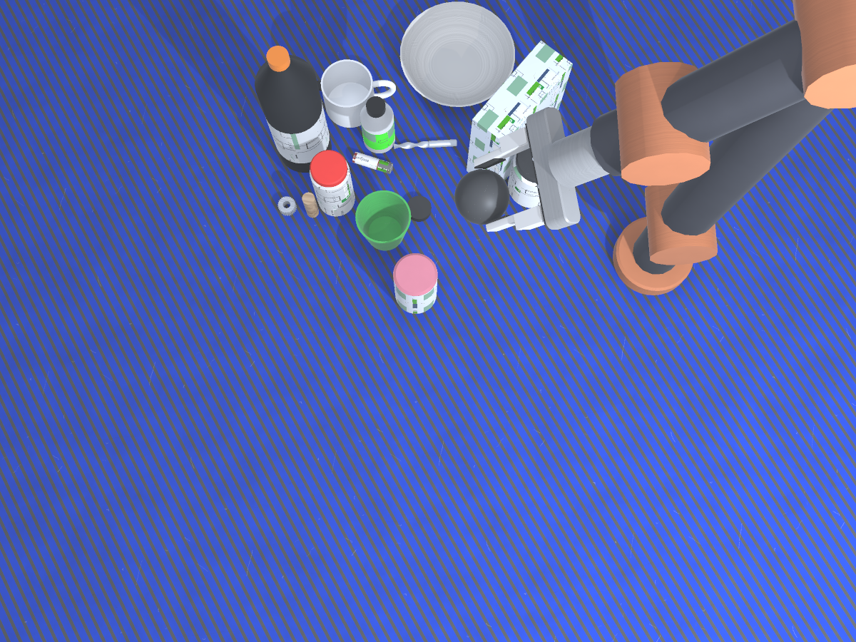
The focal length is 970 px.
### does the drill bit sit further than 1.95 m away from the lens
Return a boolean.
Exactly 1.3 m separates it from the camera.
false

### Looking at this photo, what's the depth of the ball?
1 m

